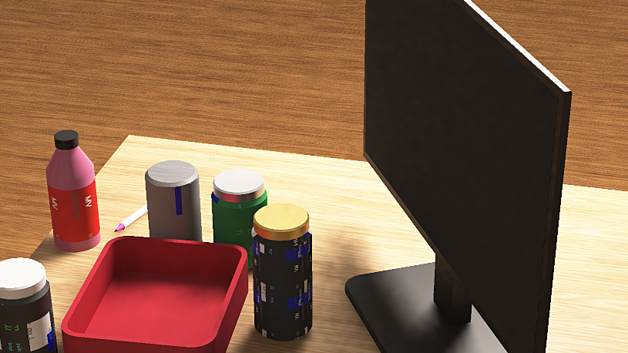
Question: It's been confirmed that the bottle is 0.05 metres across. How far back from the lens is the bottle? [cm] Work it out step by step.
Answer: Actual span ≈ 5.0 cm (given)
Opposite edges: (48, 193), (95, 188)
Span in the image = sqrt((95 - 48)^2 + (193 - 188)^2) = 47 px
Focal length ≈ 1370 px
Distance = focal length * actual span / span in the image = 1370 * 5.0 / 47 = 145.7 cm
